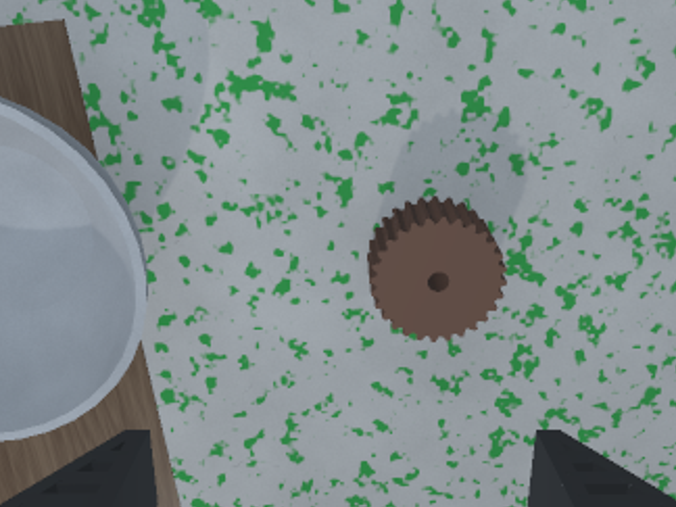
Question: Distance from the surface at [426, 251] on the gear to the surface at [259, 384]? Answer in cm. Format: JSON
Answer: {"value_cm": 8.5}

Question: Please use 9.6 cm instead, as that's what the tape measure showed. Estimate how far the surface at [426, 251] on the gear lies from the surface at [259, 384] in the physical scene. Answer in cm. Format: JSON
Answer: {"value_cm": 9.6}

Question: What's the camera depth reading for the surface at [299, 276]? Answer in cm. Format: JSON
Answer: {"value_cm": 29.4}

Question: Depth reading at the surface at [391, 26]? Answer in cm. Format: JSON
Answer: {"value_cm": 25.9}

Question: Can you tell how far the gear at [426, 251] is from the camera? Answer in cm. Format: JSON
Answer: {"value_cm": 26.5}

